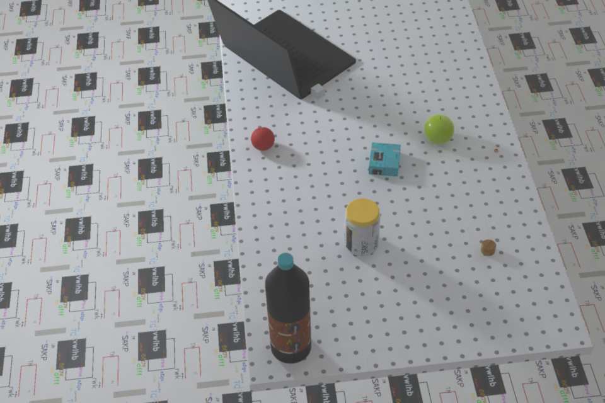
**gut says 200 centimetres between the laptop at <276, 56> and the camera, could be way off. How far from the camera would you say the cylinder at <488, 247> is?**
220 centimetres

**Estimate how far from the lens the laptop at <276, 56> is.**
248 centimetres

